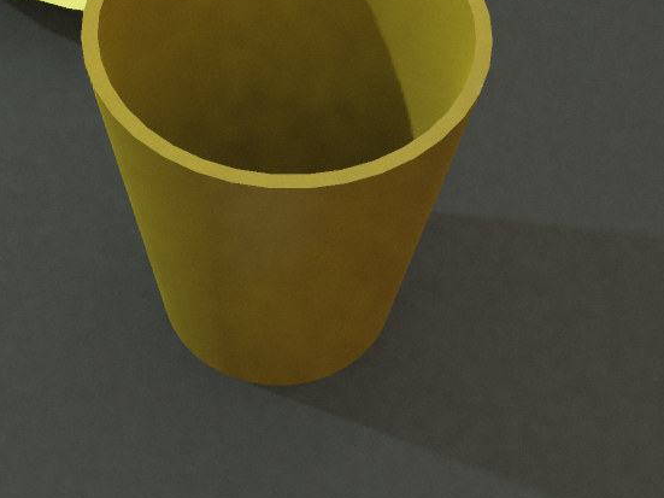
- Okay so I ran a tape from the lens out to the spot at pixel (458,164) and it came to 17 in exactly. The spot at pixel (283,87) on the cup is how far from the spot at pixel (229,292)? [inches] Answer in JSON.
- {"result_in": 3}
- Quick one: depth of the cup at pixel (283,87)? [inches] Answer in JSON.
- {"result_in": 15}
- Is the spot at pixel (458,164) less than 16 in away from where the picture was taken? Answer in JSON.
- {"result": false}
